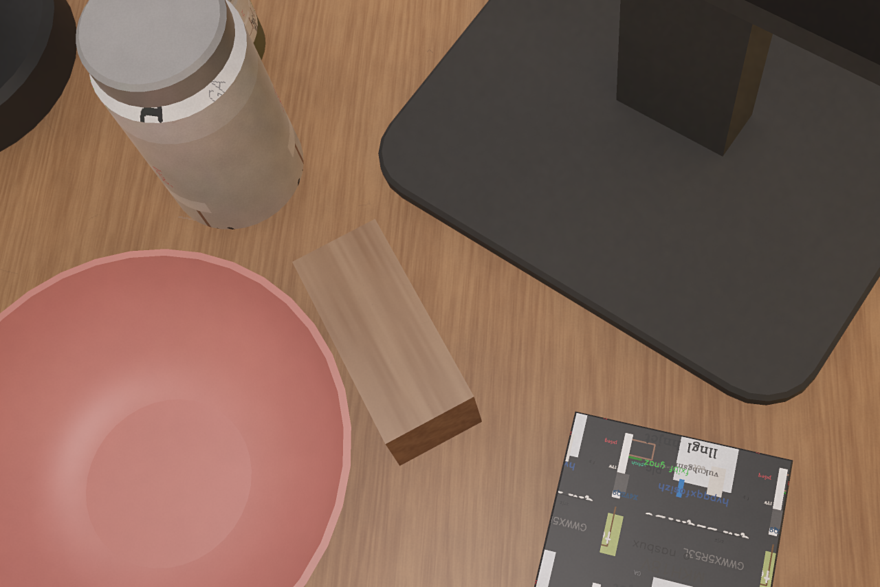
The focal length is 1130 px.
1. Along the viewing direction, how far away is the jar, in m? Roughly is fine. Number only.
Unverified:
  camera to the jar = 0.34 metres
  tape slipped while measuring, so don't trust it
0.43
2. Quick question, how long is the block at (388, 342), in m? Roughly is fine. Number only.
0.1
